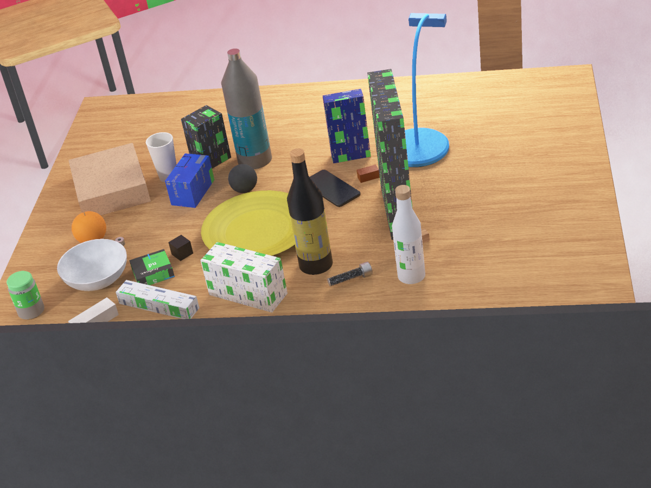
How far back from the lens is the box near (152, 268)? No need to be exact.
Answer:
Around 2.6 m
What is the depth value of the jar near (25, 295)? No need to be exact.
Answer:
Around 2.5 m
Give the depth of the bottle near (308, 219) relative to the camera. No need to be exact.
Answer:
Around 2.5 m
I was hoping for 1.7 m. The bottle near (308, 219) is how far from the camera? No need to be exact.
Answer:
Around 2.5 m
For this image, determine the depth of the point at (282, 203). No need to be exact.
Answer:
Around 2.7 m
